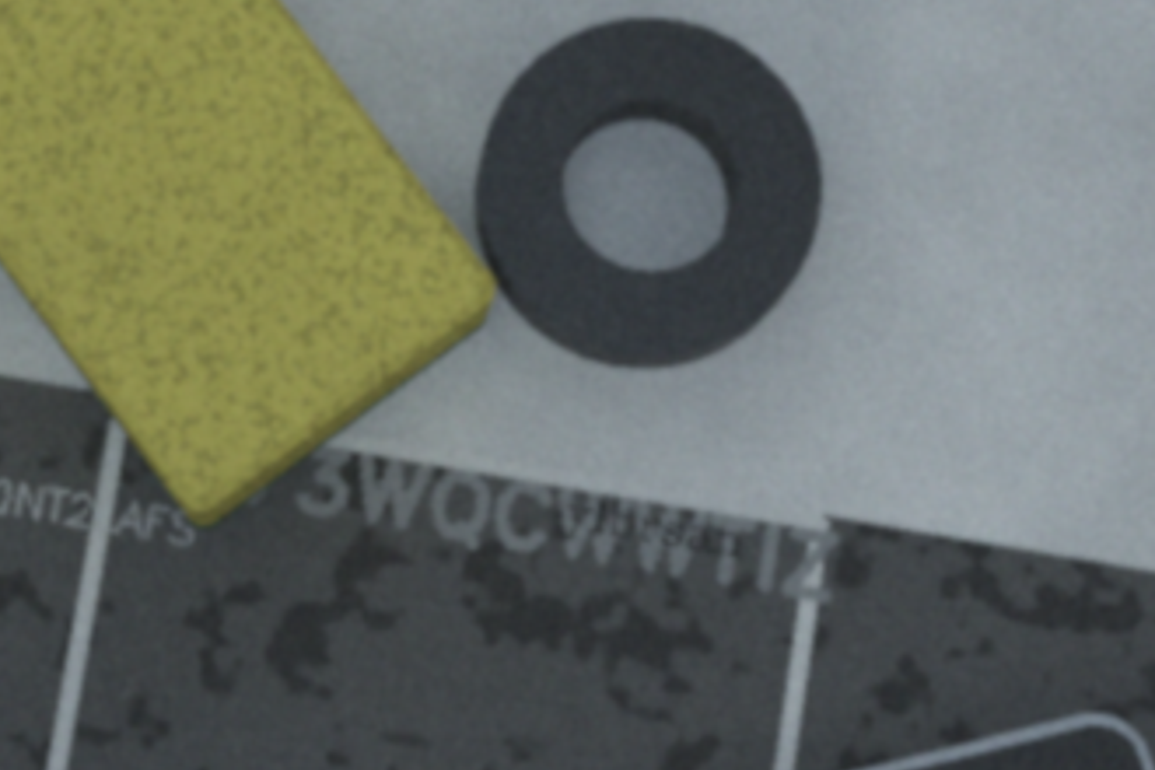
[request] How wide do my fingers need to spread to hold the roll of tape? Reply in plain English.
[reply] For the roll of tape, the width is 65 millimetres.
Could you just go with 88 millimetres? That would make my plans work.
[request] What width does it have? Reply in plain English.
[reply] In reality, the roll of tape is 65 millimetres wide.
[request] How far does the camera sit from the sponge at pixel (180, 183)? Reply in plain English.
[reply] Relative to the camera, the sponge at pixel (180, 183) sits at a depth of 691 millimetres.
